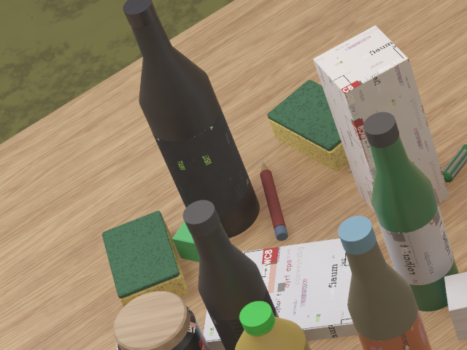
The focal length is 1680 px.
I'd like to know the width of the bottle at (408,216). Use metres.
0.06

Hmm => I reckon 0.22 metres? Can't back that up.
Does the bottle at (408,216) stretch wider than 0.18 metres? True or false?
False

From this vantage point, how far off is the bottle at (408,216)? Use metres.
1.58

